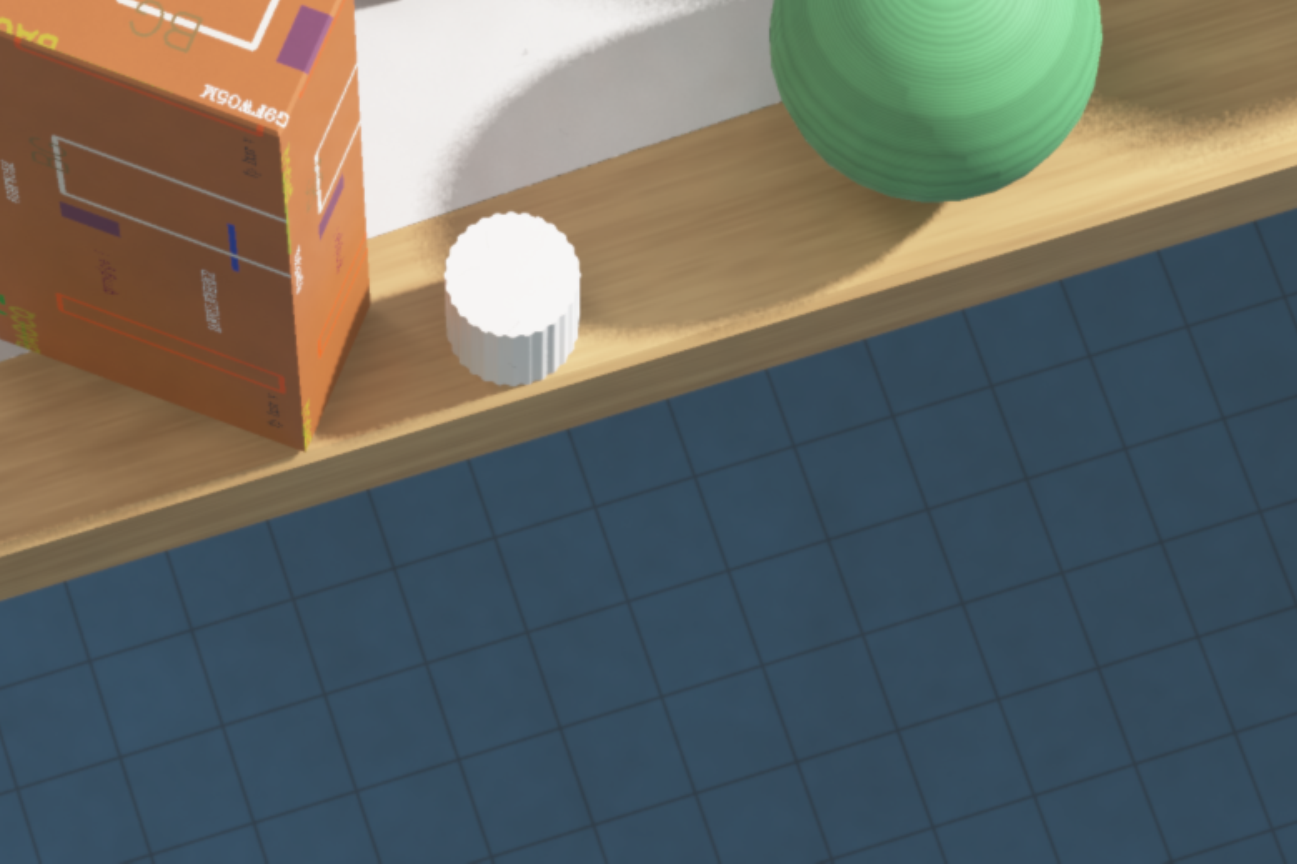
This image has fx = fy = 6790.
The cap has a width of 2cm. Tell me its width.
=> 2cm wide.
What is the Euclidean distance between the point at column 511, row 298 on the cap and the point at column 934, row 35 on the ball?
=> I get 8cm.
